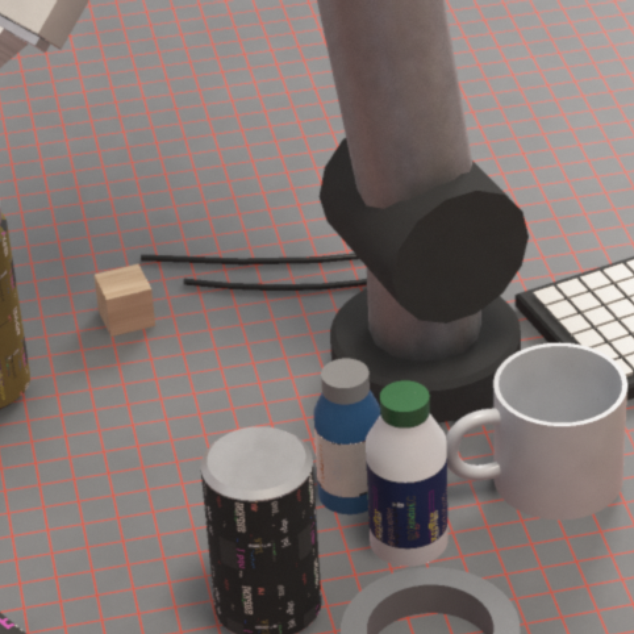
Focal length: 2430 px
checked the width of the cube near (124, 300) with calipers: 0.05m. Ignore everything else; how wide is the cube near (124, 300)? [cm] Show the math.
Actual size: about 5.0 cm (your figure)
There's nothing to calculate: the width is 5.0 cm.
